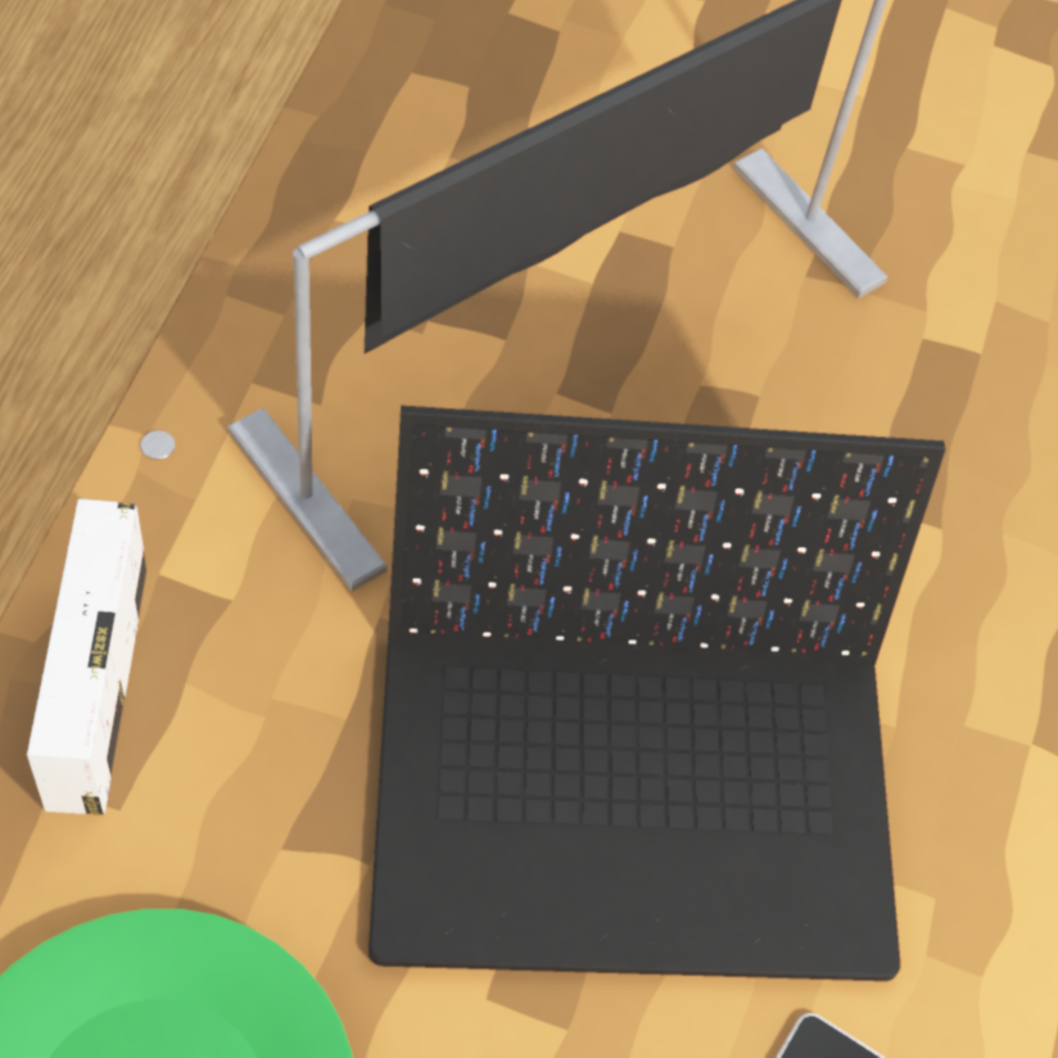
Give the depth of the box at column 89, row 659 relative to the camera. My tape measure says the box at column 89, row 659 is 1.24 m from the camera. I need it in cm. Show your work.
Distance = 124.0 cm (as stated)
No estimate is needed, so the answer is 124.0 cm.
